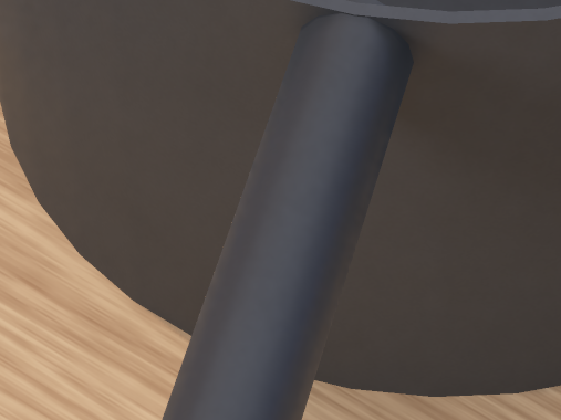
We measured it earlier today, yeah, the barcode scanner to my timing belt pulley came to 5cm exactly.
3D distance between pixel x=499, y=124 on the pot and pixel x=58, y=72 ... 10cm
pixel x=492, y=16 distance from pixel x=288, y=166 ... 6cm
